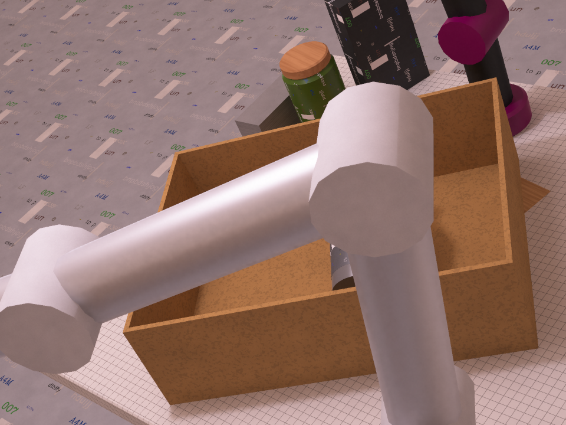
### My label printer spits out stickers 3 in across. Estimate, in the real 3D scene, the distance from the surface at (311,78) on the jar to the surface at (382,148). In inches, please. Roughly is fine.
28 in

